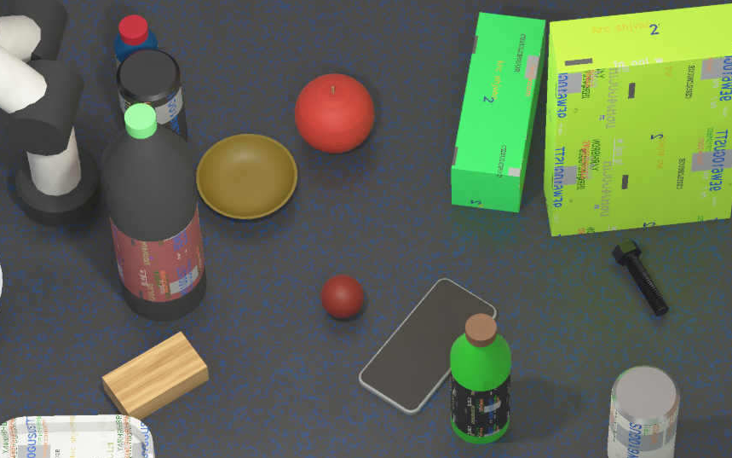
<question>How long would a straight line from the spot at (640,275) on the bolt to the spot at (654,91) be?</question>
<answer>0.24 m</answer>
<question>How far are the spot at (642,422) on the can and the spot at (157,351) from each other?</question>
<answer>0.51 m</answer>
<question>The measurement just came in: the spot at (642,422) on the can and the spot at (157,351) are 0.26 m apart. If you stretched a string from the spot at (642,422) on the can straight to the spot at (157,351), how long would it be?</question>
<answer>0.26 m</answer>
